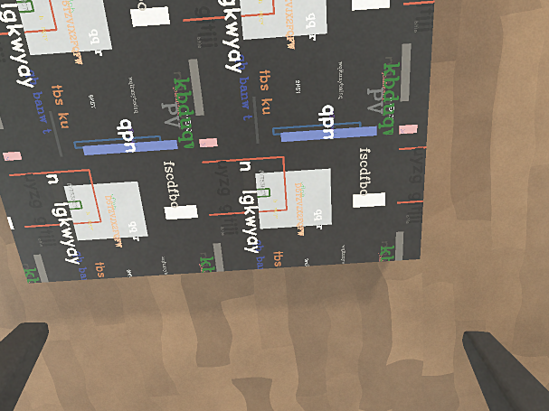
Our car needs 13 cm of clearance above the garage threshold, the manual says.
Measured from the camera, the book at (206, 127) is 22.8 cm away.
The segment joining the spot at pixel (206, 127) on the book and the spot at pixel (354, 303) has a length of 12.7 cm.
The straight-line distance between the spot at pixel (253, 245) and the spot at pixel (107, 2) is 11.6 cm.
